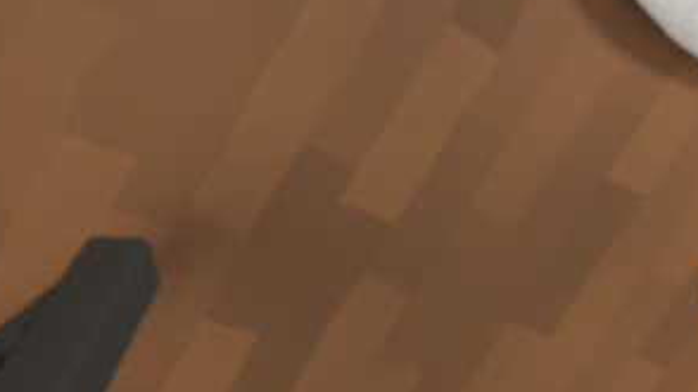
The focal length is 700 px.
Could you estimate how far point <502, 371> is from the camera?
25.2 cm
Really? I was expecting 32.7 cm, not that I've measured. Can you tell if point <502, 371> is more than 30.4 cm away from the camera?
no
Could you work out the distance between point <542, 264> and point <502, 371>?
4.4 cm
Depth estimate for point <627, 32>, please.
19.9 cm
